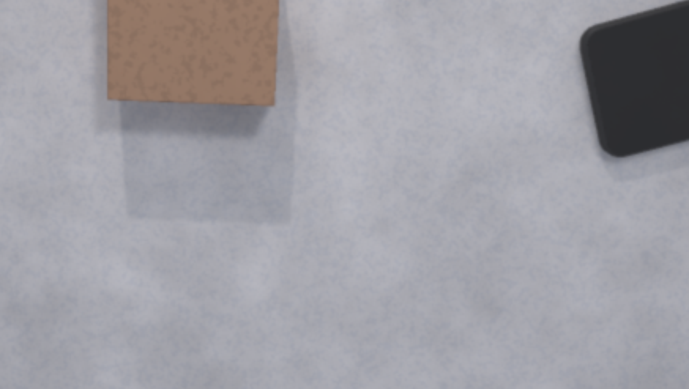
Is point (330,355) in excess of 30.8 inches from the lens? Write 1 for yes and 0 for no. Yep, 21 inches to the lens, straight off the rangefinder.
0
